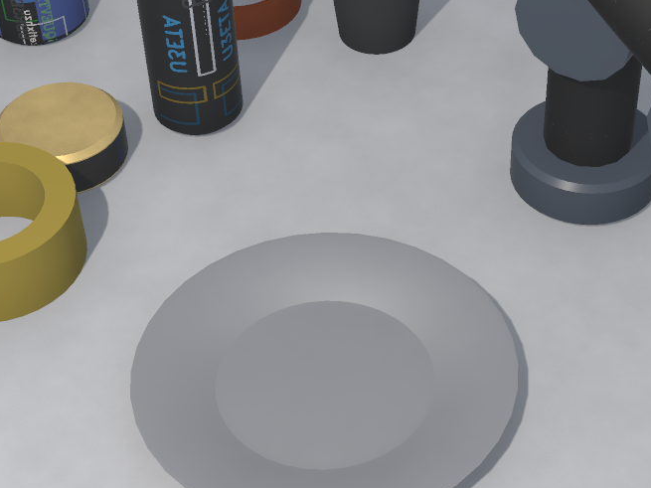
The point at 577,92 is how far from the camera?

Estimated at 0.939 m.

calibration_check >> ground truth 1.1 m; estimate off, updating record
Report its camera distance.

From what you told me, 1.1 m.

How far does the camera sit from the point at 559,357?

The camera is 1.067 m from the point at 559,357.

